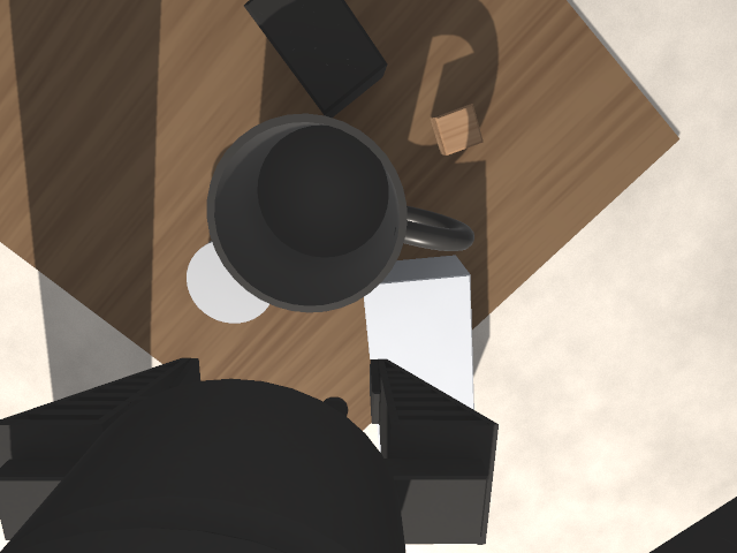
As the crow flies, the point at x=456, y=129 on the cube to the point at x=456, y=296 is 3.3 inches.
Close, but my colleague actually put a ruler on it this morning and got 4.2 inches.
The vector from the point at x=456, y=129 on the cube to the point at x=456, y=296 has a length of 4.2 inches.
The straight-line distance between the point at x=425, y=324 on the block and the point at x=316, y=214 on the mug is 4.3 inches.
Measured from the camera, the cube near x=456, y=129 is 11.8 inches away.
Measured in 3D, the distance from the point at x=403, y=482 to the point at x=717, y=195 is 13.9 inches.
